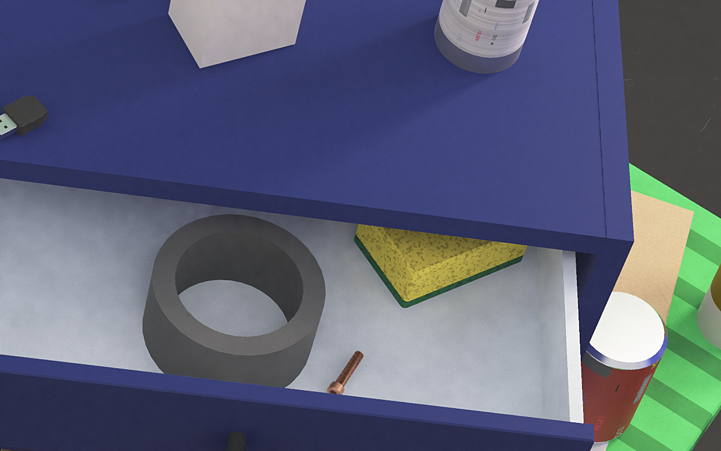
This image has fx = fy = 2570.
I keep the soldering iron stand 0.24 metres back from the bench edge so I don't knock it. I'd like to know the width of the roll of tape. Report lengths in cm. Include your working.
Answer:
Distance ≈ 149.5 cm
Opposite edges: (149, 287), (323, 308)
Apparent size = √((323 − 149)² + (308 − 287)²) = 175 px
True size = distance × apparent size / focal length = 149.5 × 175 / 2570 = 10.2 cm
